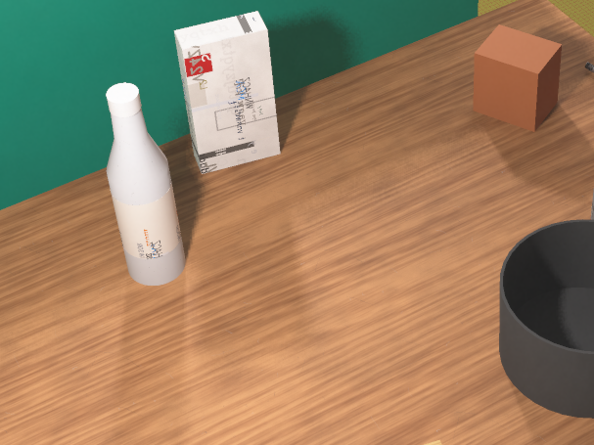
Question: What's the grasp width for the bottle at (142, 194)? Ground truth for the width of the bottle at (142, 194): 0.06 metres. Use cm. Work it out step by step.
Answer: Physical size ≈ 6.0 cm (as stated)
So the width is 6.0 cm.
